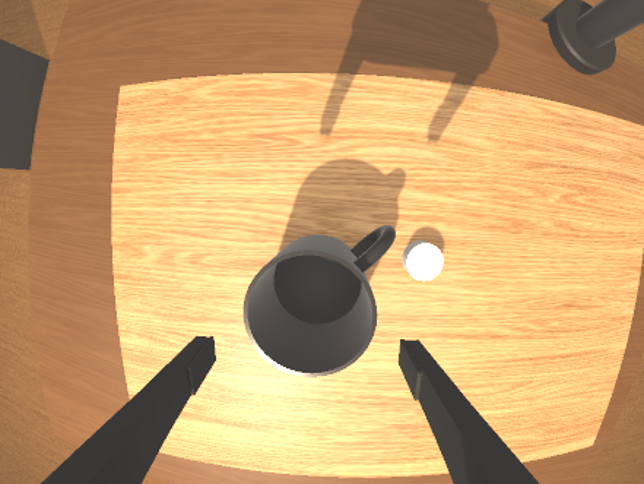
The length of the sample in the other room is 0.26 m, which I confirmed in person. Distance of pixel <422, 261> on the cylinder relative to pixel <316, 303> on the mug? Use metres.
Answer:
0.103
